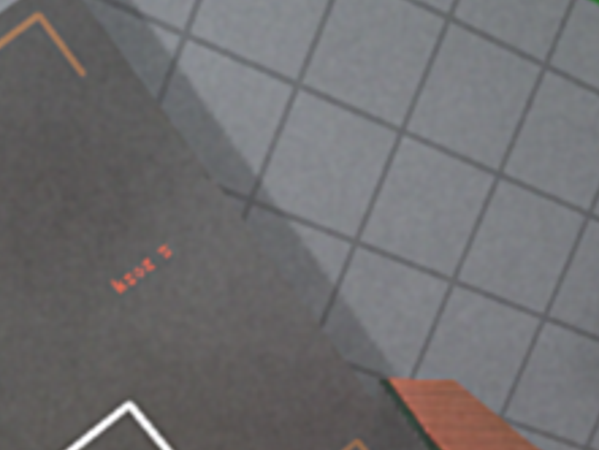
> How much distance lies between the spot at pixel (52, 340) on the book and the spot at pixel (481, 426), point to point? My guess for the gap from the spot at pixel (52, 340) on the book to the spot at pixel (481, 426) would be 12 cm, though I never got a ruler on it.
14 cm
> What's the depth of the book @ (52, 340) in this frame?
20 cm
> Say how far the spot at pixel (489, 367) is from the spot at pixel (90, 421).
15 cm
